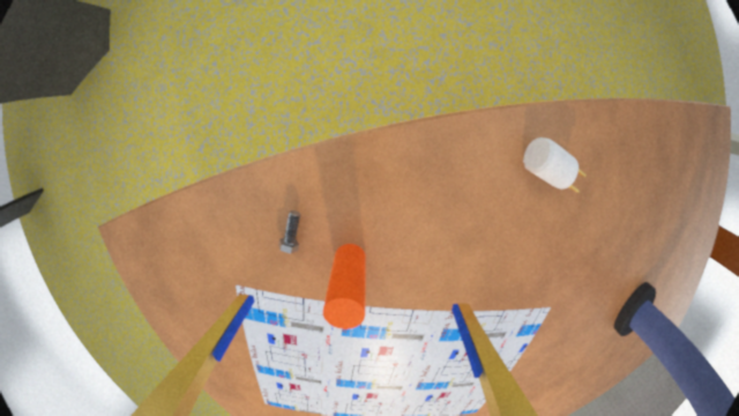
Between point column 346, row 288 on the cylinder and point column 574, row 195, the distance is 191 millimeters.
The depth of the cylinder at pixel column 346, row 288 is 126 millimeters.
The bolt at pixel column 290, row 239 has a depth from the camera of 162 millimeters.
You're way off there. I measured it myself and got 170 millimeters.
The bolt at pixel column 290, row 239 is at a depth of 170 millimeters.
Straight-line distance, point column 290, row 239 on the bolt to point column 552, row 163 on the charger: 182 millimeters.
